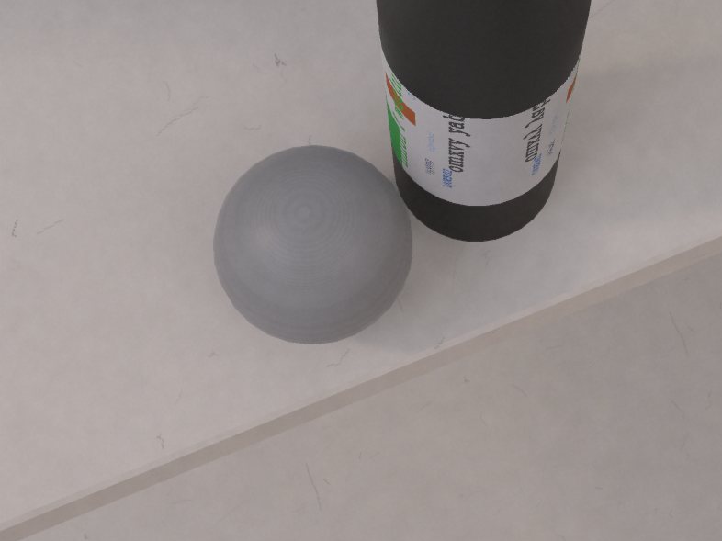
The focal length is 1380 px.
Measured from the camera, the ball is 43 cm away.
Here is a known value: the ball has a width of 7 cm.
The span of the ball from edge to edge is 7 cm.
